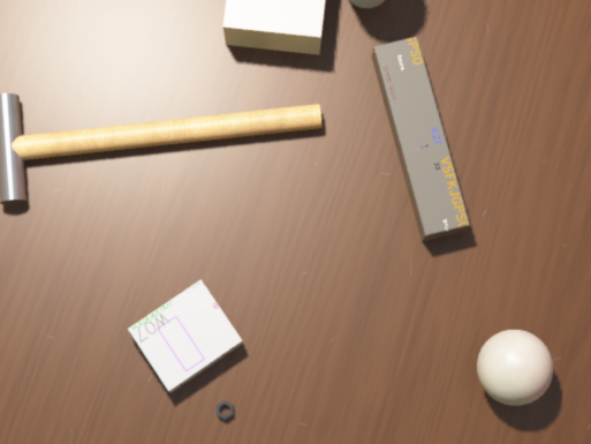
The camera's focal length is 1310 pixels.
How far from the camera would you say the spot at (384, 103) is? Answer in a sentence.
In camera coordinates, the spot at (384, 103) has a depth of 4.4 ft.

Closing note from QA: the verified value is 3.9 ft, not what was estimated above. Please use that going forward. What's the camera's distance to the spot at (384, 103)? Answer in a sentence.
Relative to the camera, the spot at (384, 103) sits at a depth of 3.9 ft.

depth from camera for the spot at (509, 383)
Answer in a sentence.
Along the camera's viewing axis, the spot at (509, 383) is 3.6 ft out.

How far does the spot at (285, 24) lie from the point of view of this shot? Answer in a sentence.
The camera sees the spot at (285, 24) at a depth of 3.8 ft.

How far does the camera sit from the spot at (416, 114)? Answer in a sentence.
The z-distance from the camera to the spot at (416, 114) is 3.8 ft.

